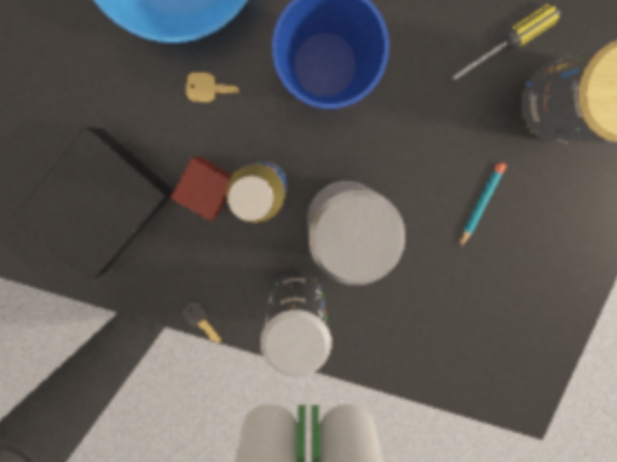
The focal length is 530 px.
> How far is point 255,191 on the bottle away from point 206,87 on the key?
That's roughly 16.9 cm.
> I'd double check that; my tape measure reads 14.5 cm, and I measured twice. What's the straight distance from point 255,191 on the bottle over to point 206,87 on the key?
That's given as 14.5 cm.
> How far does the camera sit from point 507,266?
44.9 cm from the camera.
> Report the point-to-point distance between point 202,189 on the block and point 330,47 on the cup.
14.8 cm
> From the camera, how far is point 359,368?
The camera is 46.1 cm from point 359,368.
